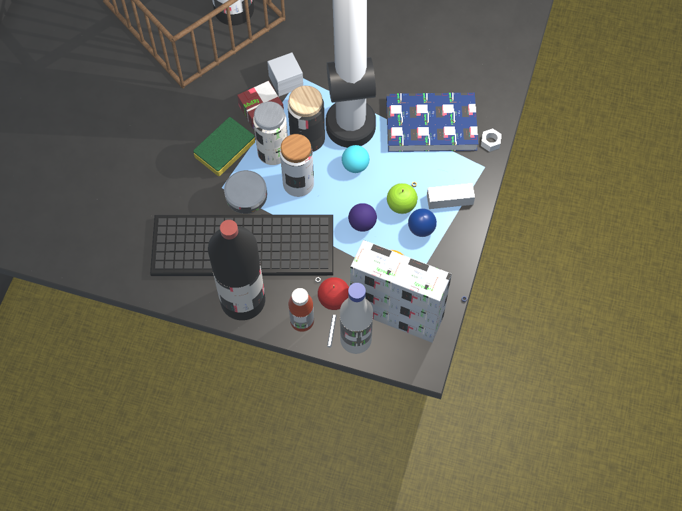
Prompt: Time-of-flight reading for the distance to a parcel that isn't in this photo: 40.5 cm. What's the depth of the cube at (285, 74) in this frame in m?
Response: 2.49m

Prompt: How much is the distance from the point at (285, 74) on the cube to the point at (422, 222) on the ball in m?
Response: 0.44m

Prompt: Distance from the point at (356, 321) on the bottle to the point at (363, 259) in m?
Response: 0.11m

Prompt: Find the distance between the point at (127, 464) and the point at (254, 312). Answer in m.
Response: 0.76m

